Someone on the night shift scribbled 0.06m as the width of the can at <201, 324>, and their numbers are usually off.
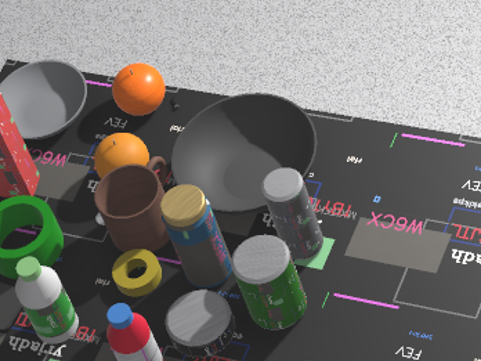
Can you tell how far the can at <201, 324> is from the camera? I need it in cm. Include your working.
Real size: about 8.2 cm
Endpoints: (171, 336), (230, 310)
Size in pixels = sqrt((230 - 171)^2 + (336 - 310)^2) = 64 px
Focal length: about 2400 px
Distance = focal length * real size / size in pixels = 2400 * 8.2 / 64 = 307.5 cm
